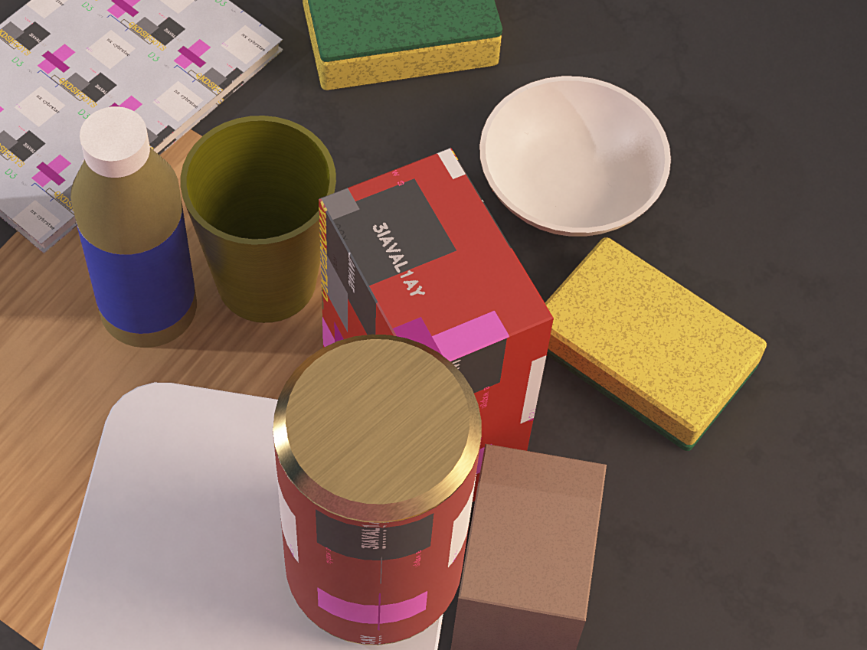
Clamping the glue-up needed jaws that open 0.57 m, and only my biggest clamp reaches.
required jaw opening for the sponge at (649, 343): 0.069 m
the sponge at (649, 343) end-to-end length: 0.103 m
